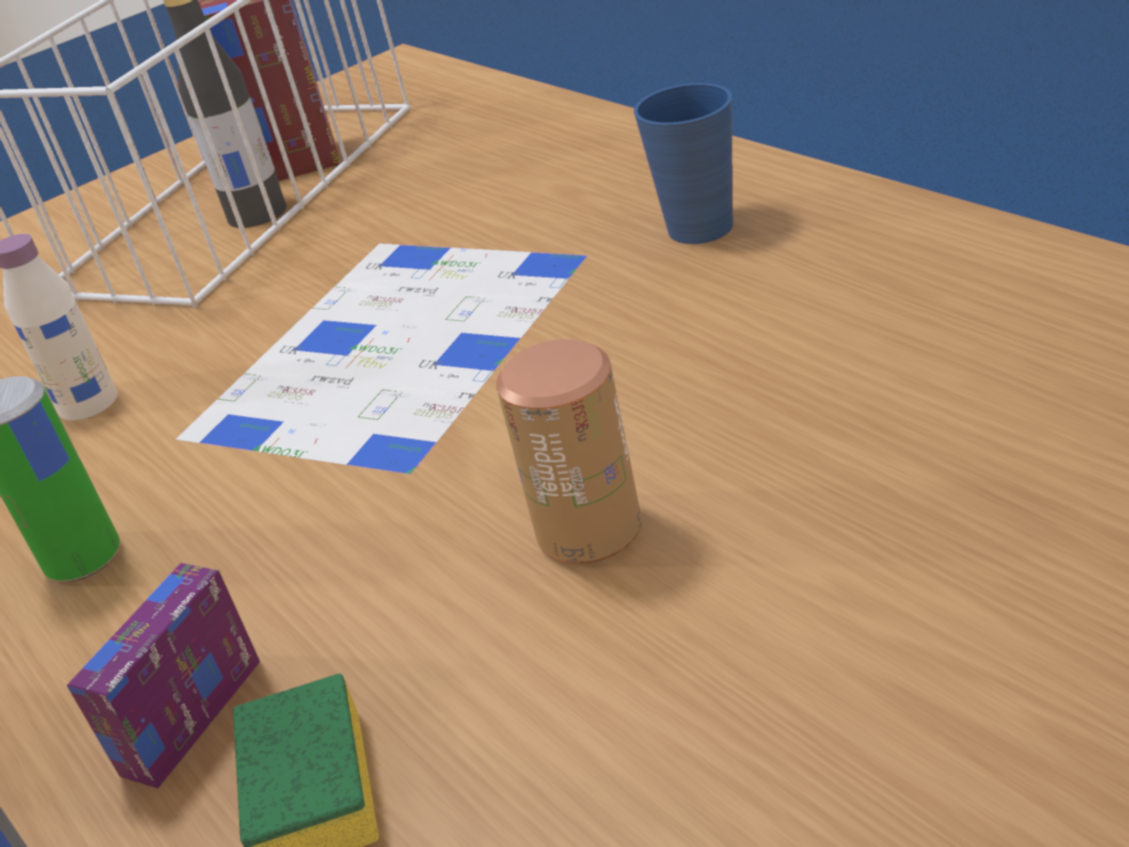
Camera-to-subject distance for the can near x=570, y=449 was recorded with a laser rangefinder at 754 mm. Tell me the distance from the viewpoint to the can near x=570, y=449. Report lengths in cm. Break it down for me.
Depth: about 75.4 cm (given)
No estimate is needed, so the answer is 75.4 cm.
